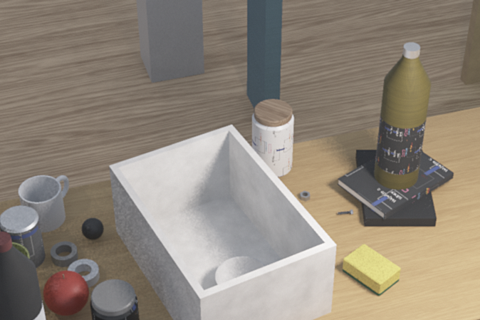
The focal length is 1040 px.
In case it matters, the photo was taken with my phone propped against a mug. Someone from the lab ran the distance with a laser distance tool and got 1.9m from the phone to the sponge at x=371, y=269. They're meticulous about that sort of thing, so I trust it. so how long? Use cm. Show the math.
Distance = 190.0 cm (your figure)
Edges: (350, 254), (393, 284)
Apparent size = √((393 - 350)² + (284 - 254)²) = 52 px
Physical size = distance · apparent size / focal length = 190.0 · 52 / 1040 = 9.5 cm
